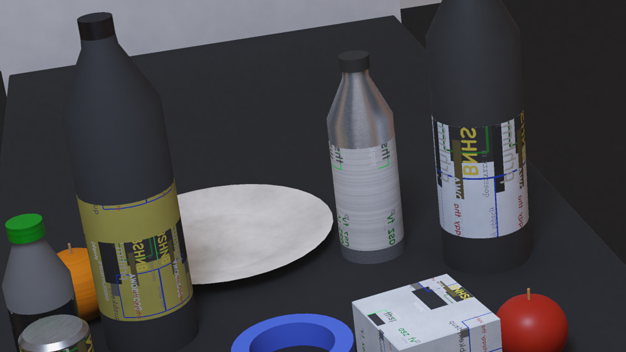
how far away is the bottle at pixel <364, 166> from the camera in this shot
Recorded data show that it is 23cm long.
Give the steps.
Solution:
Actual span ≈ 23.0 cm (given)
Edges: (353, 50), (373, 263)
Span in pixels = sqrt((373 - 353)^2 + (263 - 50)^2) = 214 px
Focal length ≈ 1310 px
Depth = focal length * actual span / span in pixels = 1310 * 23.0 / 214 = 140.8 cm
